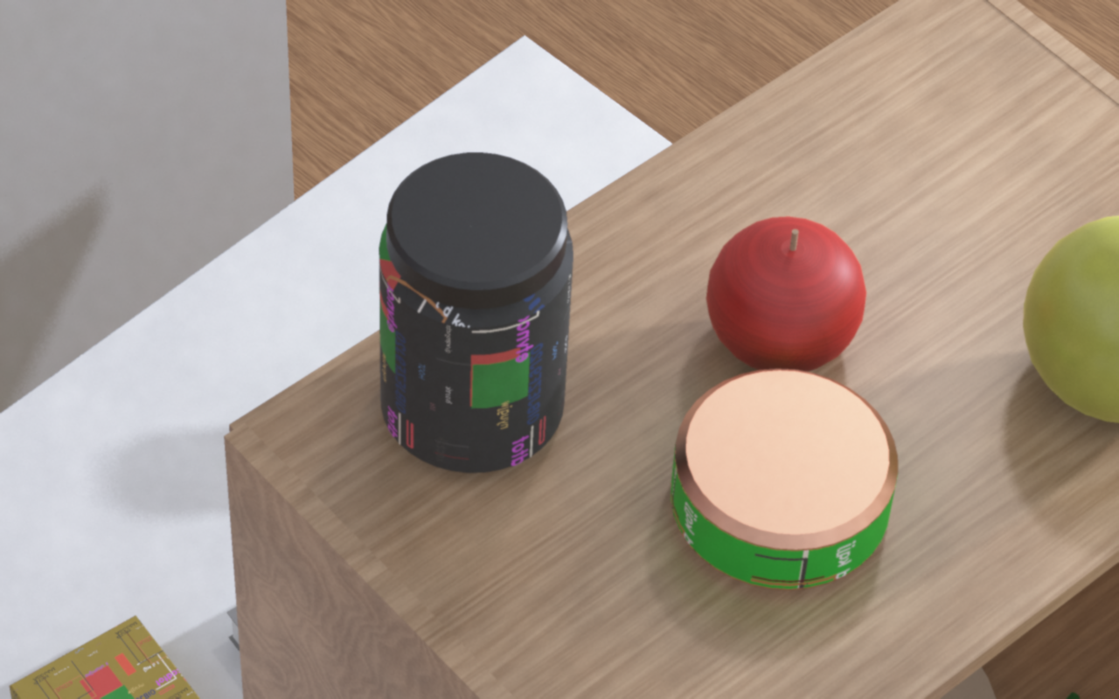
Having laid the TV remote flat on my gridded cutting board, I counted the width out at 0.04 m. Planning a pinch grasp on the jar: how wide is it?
About 0.07 m across.
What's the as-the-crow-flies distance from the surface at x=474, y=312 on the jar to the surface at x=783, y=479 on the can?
It's about 0.14 m.
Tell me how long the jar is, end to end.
I'd say 0.13 m.
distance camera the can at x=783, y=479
About 1.24 m from the camera.
